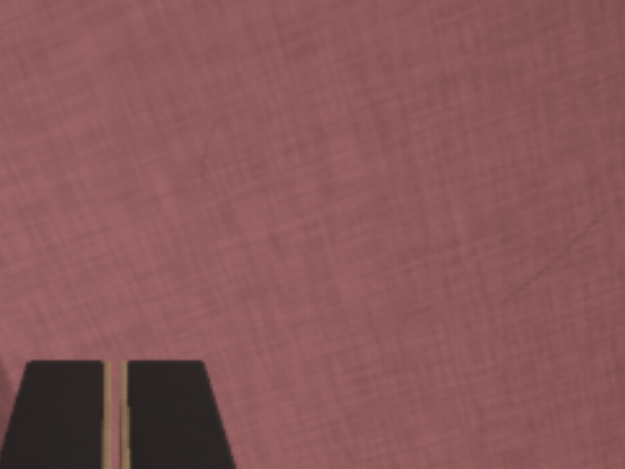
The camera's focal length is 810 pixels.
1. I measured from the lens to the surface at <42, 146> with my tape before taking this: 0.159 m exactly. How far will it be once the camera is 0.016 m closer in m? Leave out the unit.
0.143
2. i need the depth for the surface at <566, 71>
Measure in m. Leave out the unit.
0.178
